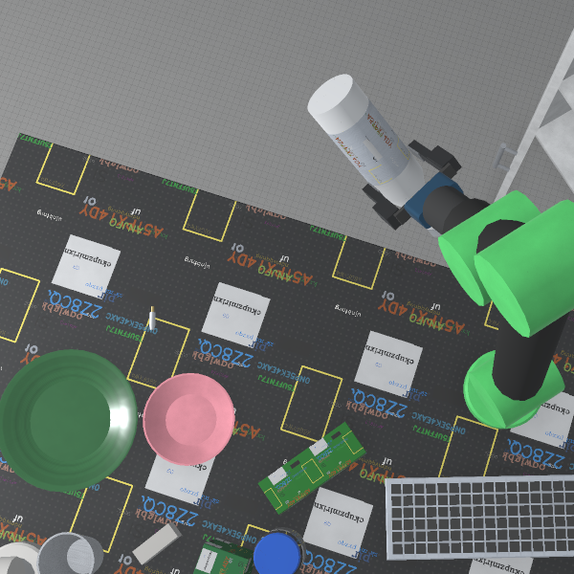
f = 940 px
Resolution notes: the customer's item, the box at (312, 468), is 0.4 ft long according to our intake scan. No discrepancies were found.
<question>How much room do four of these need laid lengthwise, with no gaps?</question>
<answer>1.6 ft</answer>
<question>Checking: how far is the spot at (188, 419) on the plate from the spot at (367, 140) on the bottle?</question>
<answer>1.4 ft</answer>
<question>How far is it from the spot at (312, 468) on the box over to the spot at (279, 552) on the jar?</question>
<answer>0.3 ft</answer>
